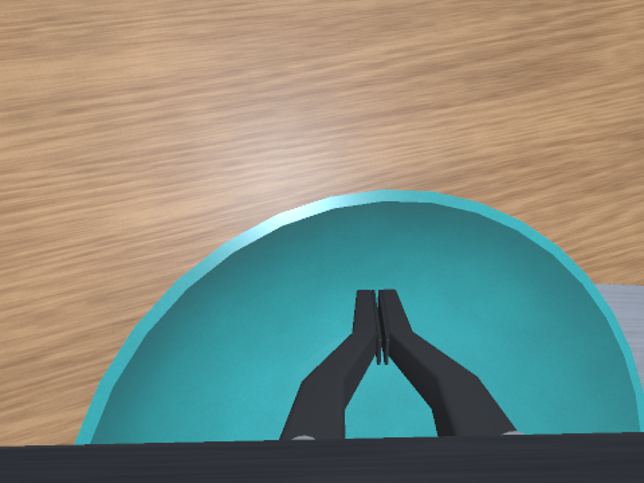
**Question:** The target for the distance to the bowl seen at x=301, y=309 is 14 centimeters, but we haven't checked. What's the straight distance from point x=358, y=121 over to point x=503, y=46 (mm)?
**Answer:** 71 millimeters

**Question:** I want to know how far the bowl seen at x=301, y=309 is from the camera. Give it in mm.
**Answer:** 119 millimeters

